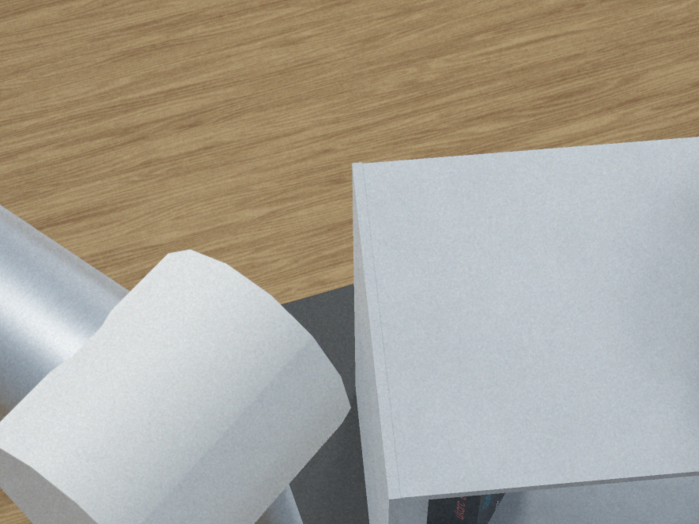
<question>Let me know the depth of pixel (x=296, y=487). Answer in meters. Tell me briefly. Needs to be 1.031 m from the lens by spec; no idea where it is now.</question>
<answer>Along the camera's viewing axis, pixel (x=296, y=487) is 1.15 m out.</answer>
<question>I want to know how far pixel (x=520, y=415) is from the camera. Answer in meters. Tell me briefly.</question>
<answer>Pixel (x=520, y=415) has a depth from the camera of 0.851 m.</answer>
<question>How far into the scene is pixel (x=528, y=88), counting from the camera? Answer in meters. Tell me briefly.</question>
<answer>The camera is separated from pixel (x=528, y=88) by 2.302 m.</answer>
